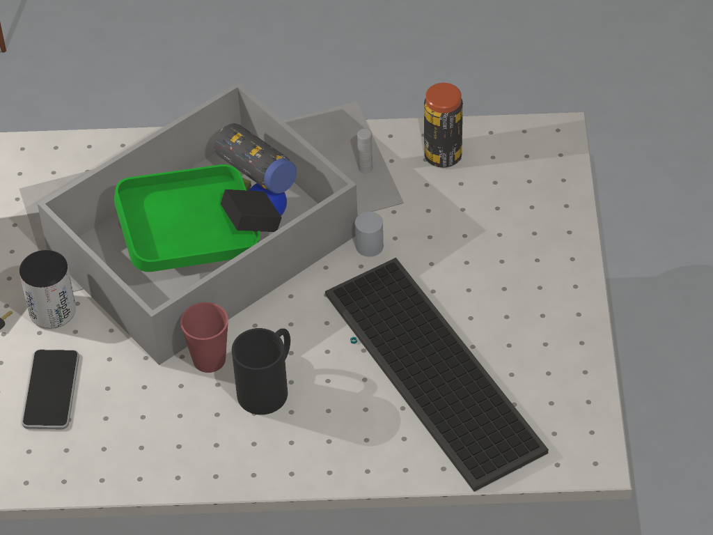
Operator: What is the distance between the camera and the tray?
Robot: 3.39 m
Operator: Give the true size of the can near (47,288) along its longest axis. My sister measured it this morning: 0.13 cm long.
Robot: About 0.13 m, going by the photo. Is 0.13 cm a typo?
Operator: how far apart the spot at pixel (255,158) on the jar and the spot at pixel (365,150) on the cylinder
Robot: 0.2 m
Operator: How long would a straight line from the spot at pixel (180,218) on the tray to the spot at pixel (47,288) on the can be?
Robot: 0.24 m
